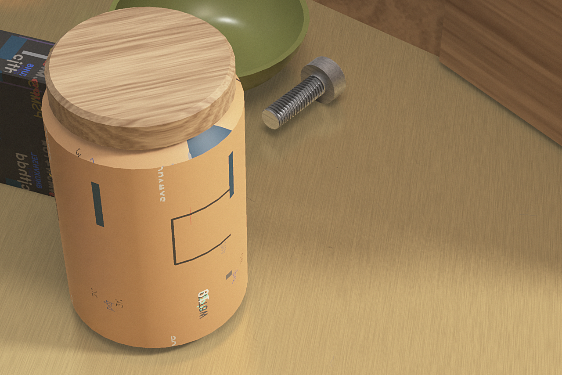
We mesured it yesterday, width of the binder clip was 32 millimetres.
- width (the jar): 77 millimetres
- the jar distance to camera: 511 millimetres
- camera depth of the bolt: 692 millimetres
